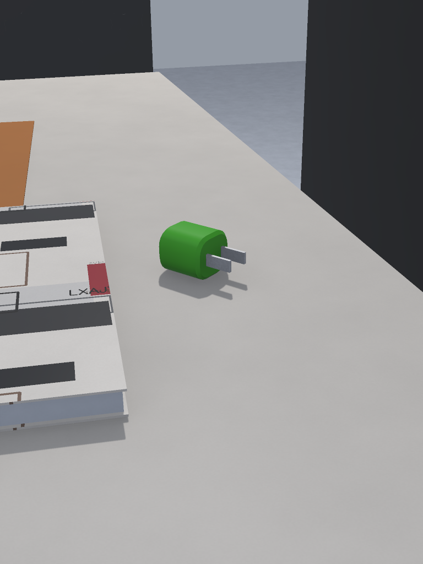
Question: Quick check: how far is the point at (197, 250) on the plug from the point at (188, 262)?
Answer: 0.9 centimetres

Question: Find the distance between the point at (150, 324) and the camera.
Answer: 34.5 centimetres

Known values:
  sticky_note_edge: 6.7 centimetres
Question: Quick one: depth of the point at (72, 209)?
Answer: 44.9 centimetres

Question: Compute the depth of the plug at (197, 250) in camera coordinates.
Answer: 37.6 centimetres

